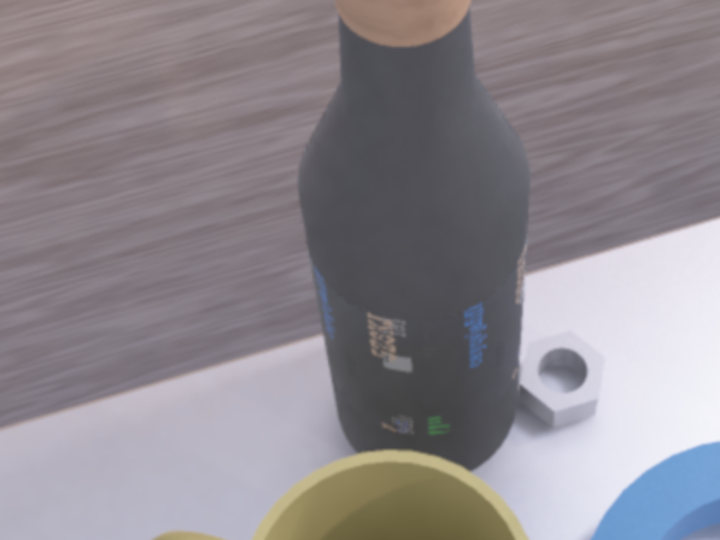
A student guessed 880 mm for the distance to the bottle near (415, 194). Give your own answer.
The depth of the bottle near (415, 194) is 377 mm.
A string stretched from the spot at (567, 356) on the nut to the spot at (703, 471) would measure 63 mm.
